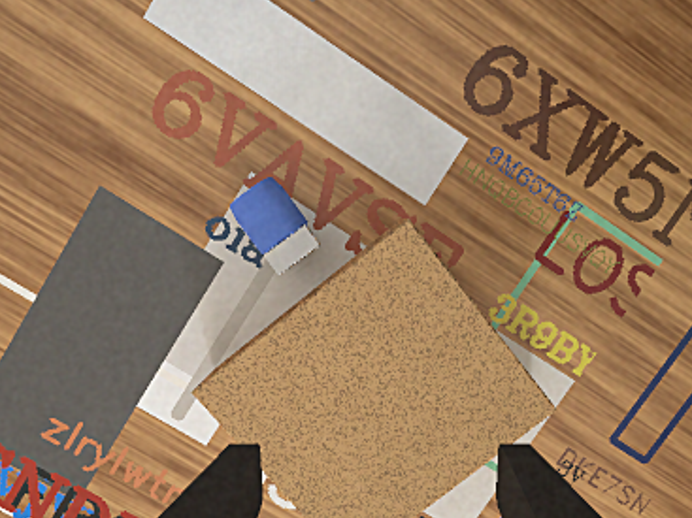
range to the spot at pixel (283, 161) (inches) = 8.7
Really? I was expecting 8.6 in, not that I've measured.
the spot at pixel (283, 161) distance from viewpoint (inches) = 8.7
